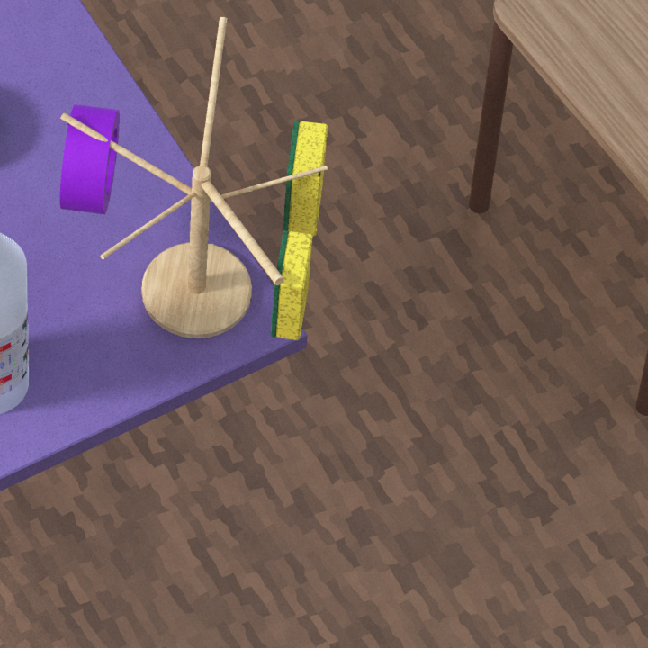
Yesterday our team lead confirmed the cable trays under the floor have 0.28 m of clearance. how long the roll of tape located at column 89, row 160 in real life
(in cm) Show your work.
Depth ~ 465.2 cm
Edges: (82, 210), (96, 107)
Apparent span = sqrt((96 - 82)**2 + (210 - 107)**2) = 104 px
Focal length ~ 4290 px
True span = depth * apparent span / focal length = 465.2 * 104 / 4290 = 11.3 cm
